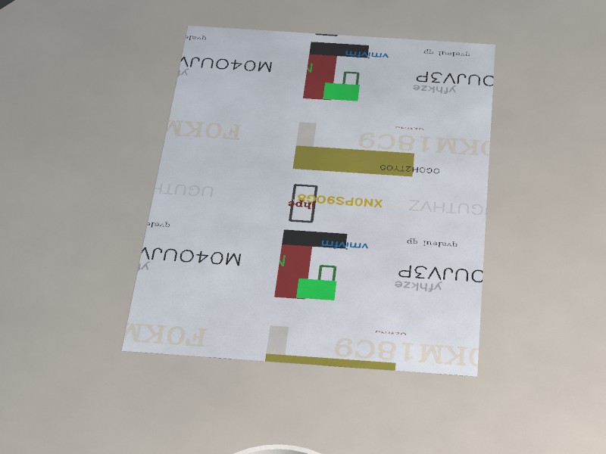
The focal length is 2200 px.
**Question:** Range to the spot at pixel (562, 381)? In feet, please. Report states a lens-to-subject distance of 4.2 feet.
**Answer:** 4.2

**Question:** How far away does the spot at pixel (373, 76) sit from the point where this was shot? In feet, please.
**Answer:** 4.8

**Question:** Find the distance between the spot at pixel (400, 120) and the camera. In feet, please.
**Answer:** 4.7

